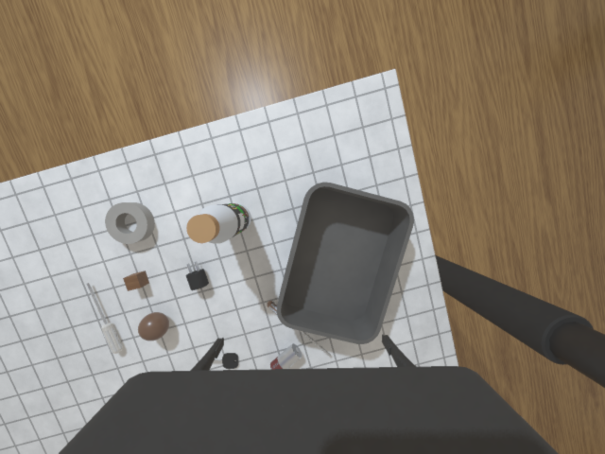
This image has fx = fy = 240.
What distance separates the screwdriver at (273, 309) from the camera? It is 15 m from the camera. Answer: Roughly 15.2 inches. The 15 m figure must have the wrong number or unit.
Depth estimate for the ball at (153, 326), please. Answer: 14.2 inches
